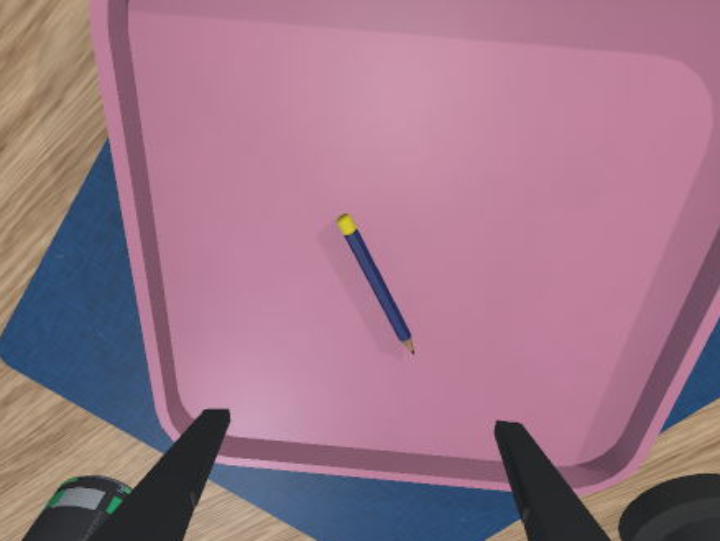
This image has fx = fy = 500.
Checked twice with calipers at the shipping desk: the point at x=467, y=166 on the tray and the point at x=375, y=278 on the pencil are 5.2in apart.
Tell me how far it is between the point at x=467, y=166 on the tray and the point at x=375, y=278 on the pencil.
5.2in

